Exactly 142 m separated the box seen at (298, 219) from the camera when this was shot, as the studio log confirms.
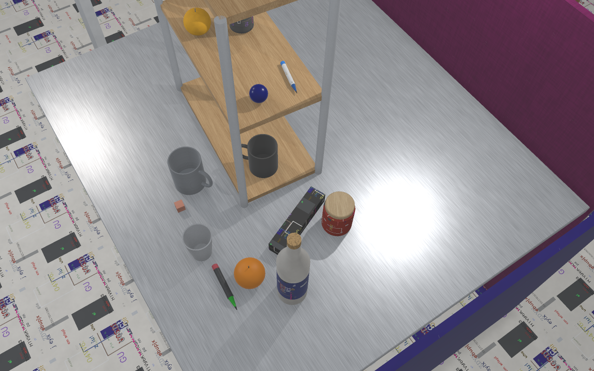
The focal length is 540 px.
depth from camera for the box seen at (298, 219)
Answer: I think there's been a mix-up: it looks like 142 cm, not 142 m.
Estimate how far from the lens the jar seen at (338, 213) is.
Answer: 135 cm
